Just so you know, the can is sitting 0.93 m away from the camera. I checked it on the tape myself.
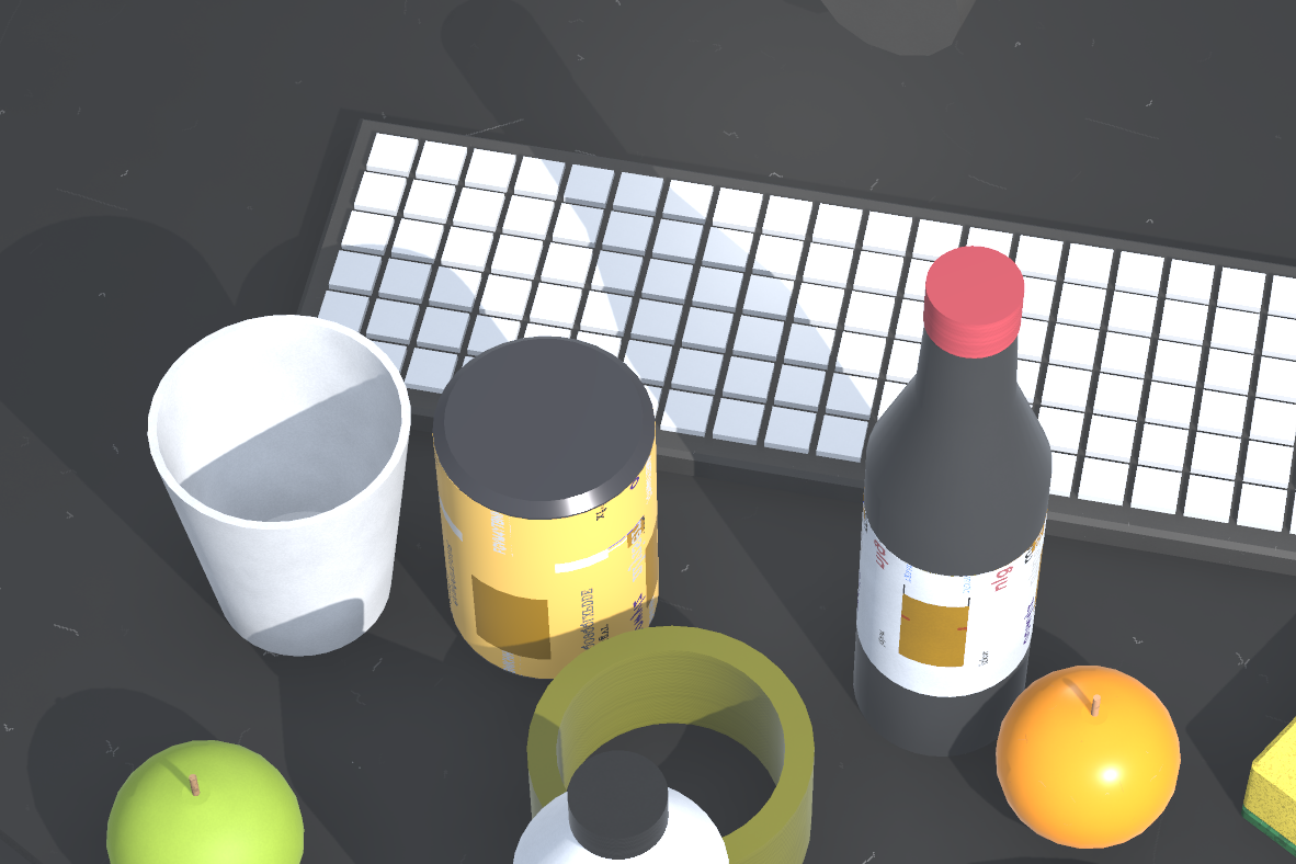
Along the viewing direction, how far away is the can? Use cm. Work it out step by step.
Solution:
Depth ≈ 93.0 cm (your figure)
No estimate is needed, so the answer is 93.0 cm.
